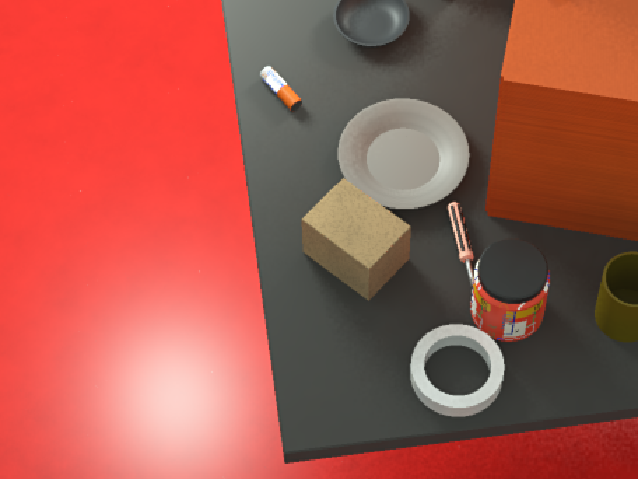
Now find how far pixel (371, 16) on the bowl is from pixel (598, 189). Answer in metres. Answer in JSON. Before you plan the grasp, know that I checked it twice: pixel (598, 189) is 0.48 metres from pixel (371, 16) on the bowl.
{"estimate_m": 0.48}
